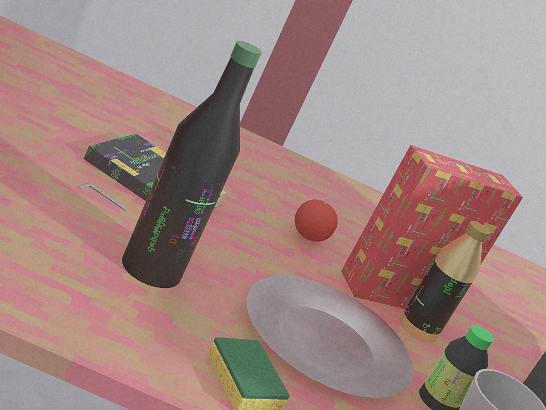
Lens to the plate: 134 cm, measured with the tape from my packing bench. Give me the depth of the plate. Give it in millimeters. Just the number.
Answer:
1340
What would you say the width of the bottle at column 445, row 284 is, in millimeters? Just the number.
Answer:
70
